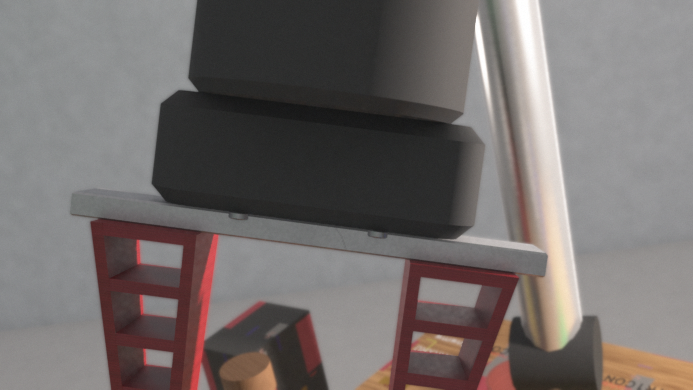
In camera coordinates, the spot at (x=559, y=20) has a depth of 2711 millimeters.
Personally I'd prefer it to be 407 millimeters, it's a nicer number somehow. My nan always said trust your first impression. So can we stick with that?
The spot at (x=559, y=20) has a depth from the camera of 2711 millimeters.
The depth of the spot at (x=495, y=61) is 569 millimeters.
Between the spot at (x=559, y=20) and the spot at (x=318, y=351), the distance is 2092 millimeters.
